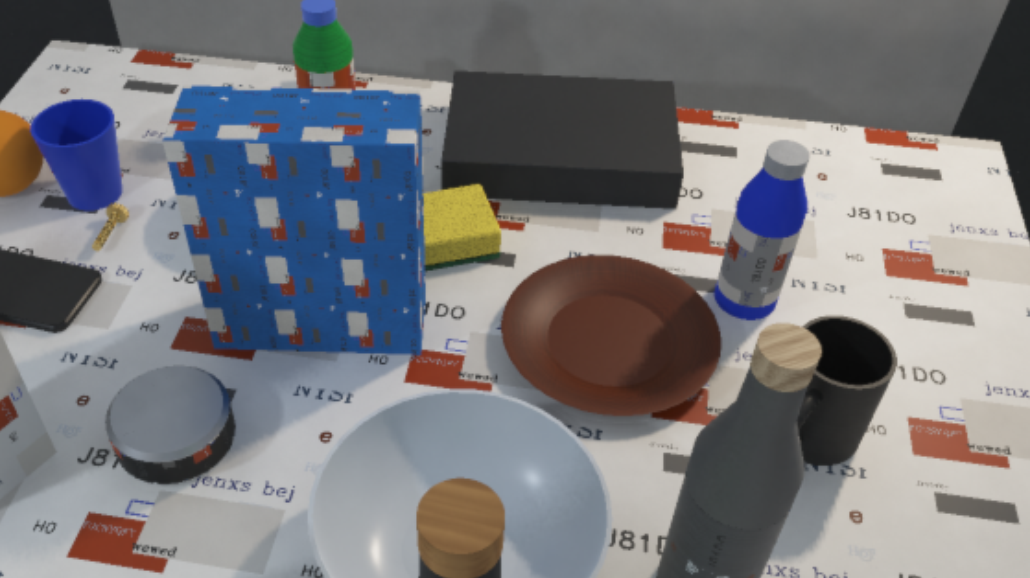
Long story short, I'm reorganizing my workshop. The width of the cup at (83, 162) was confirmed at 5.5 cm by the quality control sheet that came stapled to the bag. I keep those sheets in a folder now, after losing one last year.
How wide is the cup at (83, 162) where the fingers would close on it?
5.5 cm.
